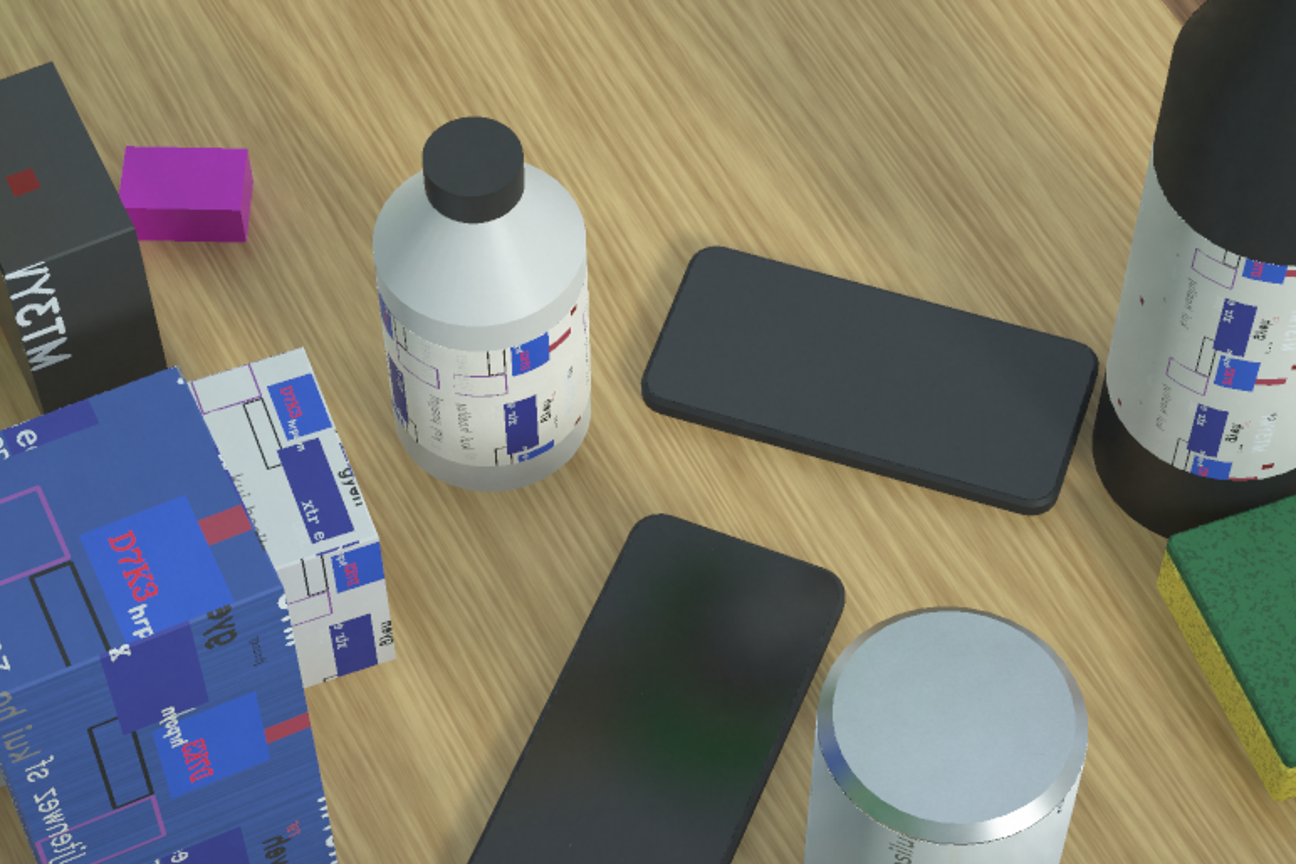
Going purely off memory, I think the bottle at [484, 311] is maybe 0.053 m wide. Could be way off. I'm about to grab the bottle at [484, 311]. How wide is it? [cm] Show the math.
Distance ≈ 97.6 cm
Edges: (380, 310), (586, 298)
Size in pixels = √((586 - 380)² + (310 - 298)²) = 206 px
Focal length ≈ 3180 px
Physical size = distance · size in pixels / focal length = 97.6 · 206 / 3180 = 6.3 cm
